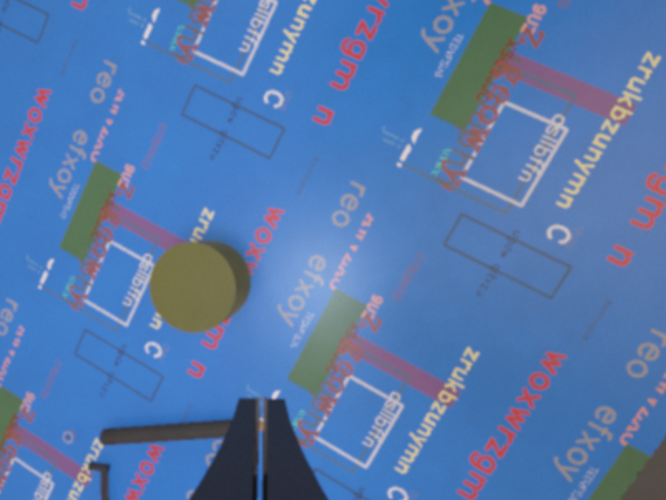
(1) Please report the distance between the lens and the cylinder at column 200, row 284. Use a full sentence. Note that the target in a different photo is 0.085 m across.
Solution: Seen from the camera, the cylinder at column 200, row 284 lies at a depth of 0.308 m.
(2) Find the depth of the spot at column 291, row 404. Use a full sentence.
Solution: The distance between the lens and the spot at column 291, row 404 is 0.351 m.
